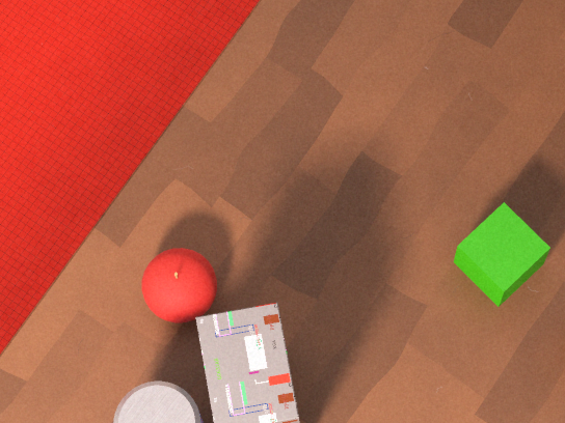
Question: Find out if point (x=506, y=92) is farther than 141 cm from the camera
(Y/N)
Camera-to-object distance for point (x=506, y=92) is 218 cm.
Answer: Y.

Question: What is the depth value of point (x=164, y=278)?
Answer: The depth is 205 cm.

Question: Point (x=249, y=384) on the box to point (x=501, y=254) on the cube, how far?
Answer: Straight line: 34 cm.

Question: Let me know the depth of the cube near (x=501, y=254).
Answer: 206 cm from the camera.

